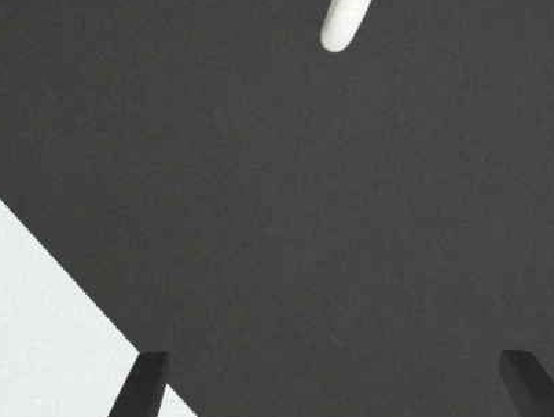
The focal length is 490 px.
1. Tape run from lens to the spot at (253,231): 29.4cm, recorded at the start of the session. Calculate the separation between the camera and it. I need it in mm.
294
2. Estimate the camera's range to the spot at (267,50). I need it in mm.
242
